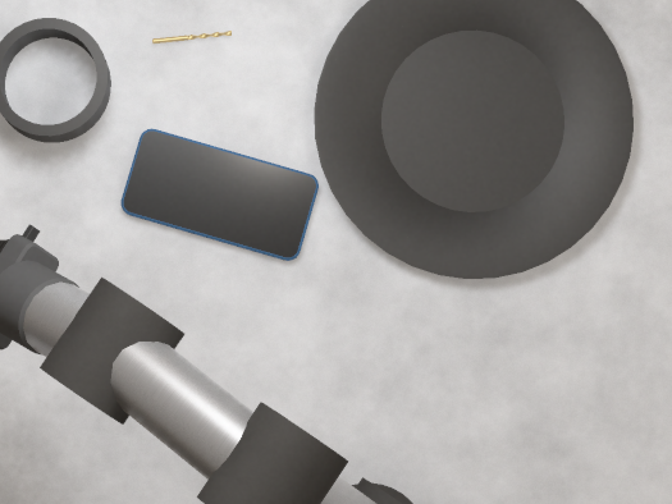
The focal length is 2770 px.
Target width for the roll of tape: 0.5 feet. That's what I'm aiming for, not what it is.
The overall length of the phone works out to 0.5 feet.
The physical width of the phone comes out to 0.2 feet.
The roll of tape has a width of 0.3 feet.
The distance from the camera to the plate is 7.2 feet.
